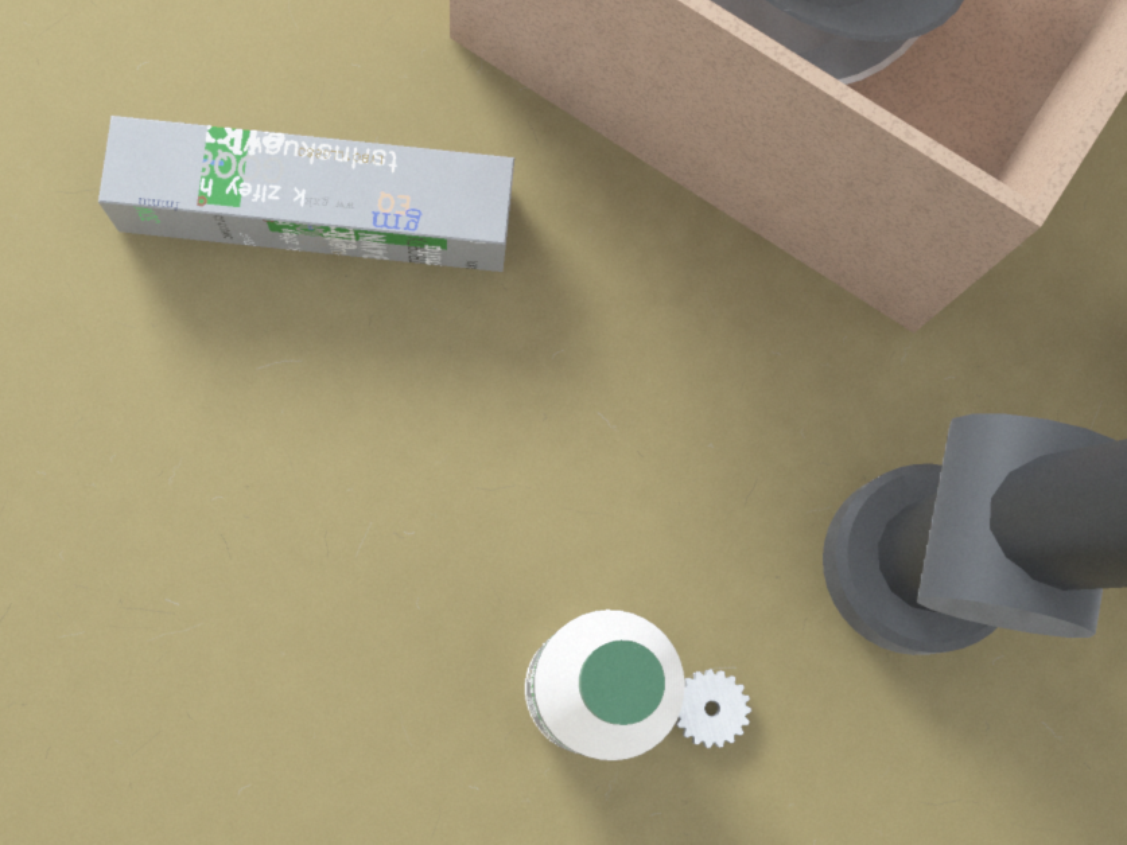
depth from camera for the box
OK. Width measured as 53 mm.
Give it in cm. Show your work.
True size = 5.3 cm (given)
Edges: (299, 249), (311, 138)
Size in the image = sqrt((311 - 299)^2 + (249 - 138)^2) = 112 px
Focal length ≈ 1660 px
Distance from the camera = focal length * true size / size in the image = 1660 * 5.3 / 112 = 78.6 cm
